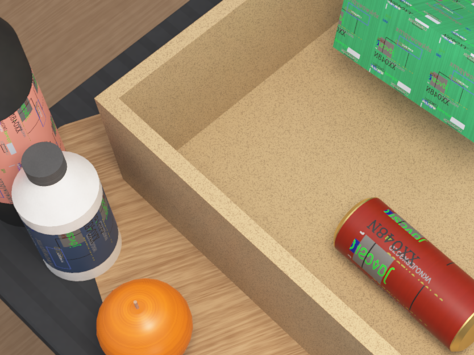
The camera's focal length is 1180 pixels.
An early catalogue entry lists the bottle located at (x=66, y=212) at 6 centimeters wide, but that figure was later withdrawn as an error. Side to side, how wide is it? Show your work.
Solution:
Depth ~ 88.1 cm
Opposite edges: (27, 229), (103, 191)
Size in the image = sqrt((103 - 27)**2 + (229 - 191)**2) = 85 px
Actual size = depth * size in the image / focal length = 88.1 * 85 / 1180 = 6.3 cm
